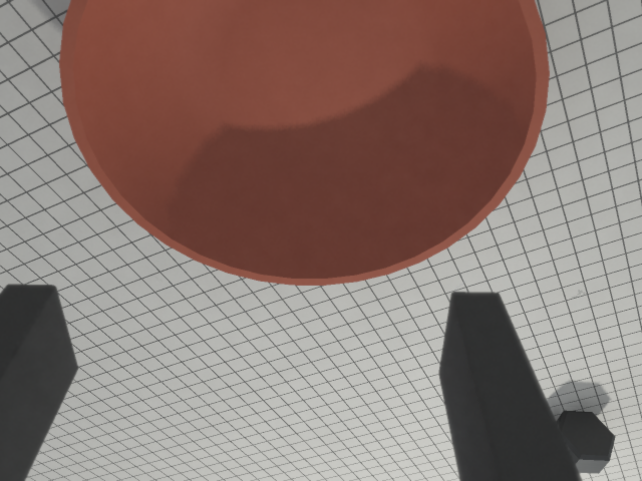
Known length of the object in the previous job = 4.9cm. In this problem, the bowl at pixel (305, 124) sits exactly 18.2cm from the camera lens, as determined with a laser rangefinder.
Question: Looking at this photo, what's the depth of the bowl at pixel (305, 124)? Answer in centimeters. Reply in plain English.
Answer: The stated value is 18.2cm.

